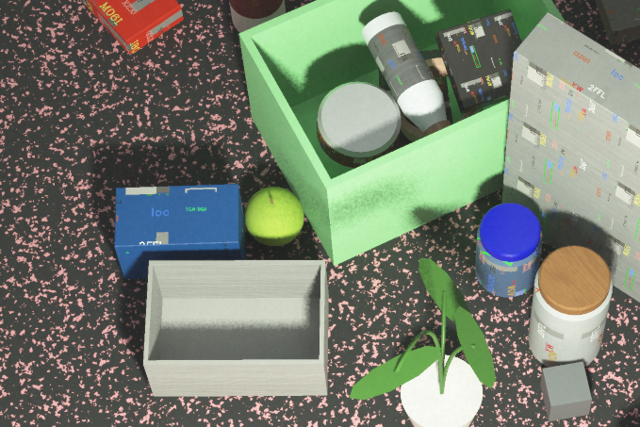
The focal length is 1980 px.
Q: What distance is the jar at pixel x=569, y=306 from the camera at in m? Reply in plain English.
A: Estimated at 1.9 meters.
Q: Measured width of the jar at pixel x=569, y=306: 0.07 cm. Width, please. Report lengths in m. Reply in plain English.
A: That 0.07 cm doesn't fit this picture. I'd estimate 0.07 meters.
